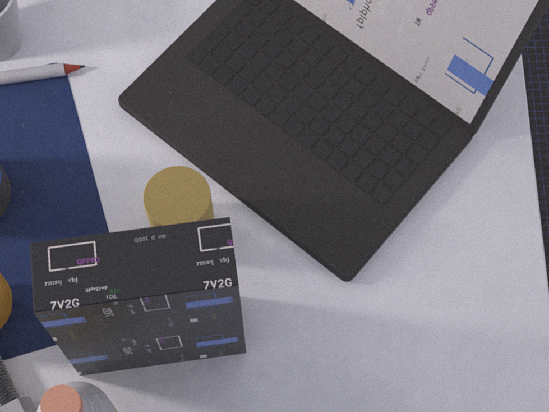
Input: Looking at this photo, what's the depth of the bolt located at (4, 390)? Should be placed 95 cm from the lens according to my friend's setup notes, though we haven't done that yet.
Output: 96.8 cm.
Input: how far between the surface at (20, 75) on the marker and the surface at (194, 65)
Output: 18.2 cm.
